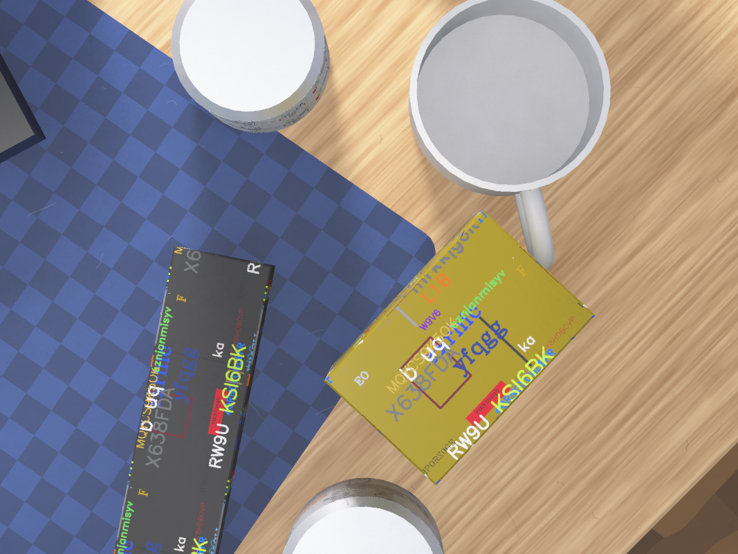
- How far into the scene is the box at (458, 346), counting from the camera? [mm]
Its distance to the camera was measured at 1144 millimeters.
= 1144
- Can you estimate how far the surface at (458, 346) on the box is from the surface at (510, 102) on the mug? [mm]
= 197
